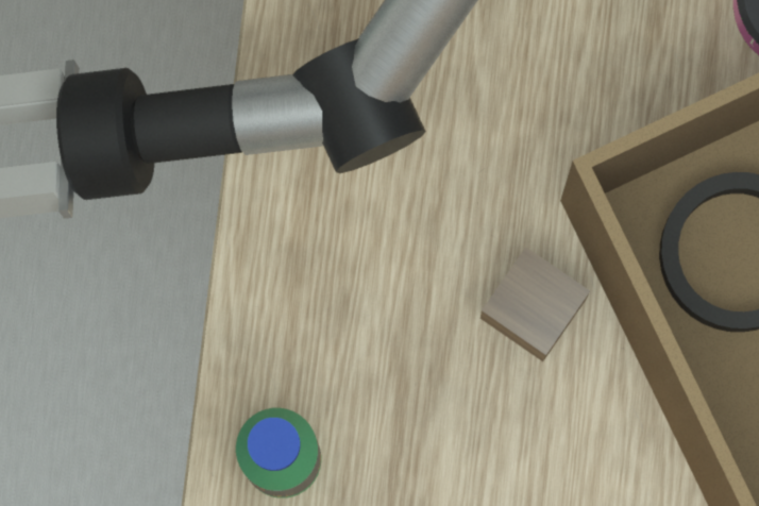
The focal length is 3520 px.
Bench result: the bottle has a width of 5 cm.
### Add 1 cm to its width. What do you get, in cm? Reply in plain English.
It works out to 6 cm.

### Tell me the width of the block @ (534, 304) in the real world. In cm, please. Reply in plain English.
5 cm wide.

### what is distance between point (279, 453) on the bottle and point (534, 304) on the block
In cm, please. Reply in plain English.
It comes to 21 cm.

